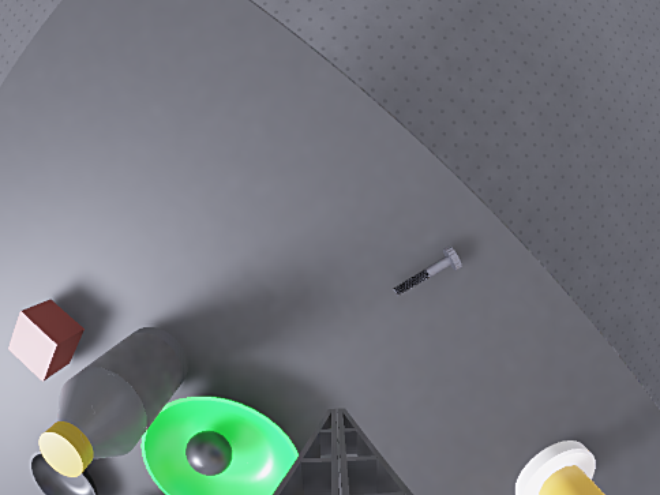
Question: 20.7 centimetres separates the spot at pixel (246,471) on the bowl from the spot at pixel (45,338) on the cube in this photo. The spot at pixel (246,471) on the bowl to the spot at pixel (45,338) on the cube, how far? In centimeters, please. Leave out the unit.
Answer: 20.7

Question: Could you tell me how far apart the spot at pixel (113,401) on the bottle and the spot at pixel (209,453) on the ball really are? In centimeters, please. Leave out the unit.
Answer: 11.1

